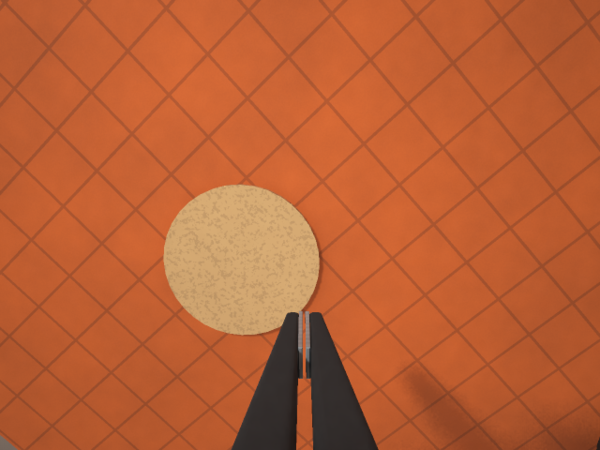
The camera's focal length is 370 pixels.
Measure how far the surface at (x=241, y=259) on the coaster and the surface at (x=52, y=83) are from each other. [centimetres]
16.1 cm
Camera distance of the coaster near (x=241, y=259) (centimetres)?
24.8 cm
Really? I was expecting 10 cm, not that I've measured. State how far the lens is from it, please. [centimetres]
24.8 cm
